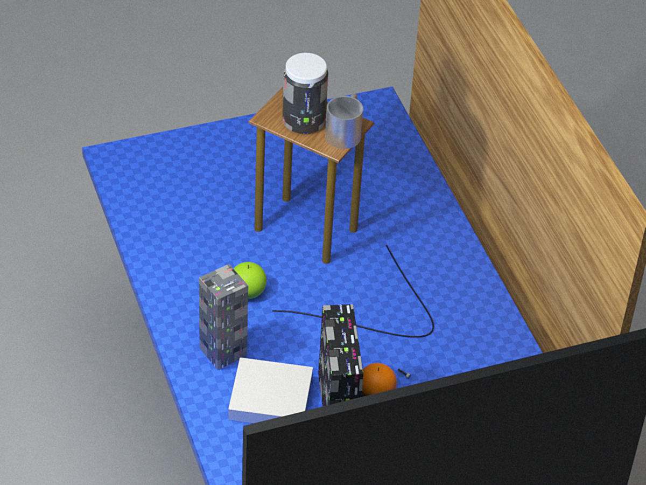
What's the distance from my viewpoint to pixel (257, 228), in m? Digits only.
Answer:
3.95
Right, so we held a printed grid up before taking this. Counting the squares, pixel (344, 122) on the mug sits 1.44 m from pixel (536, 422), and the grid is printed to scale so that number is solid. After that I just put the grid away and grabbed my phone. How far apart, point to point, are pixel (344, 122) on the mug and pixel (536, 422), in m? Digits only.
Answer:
1.44
